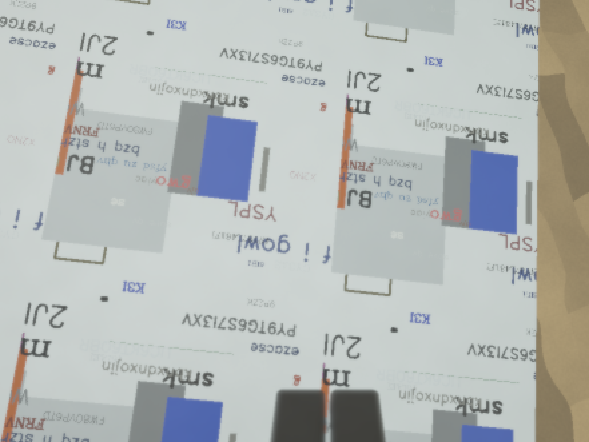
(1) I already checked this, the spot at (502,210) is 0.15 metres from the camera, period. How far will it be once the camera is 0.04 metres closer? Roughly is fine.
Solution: 0.11 metres
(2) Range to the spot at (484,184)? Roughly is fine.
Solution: 0.15 metres
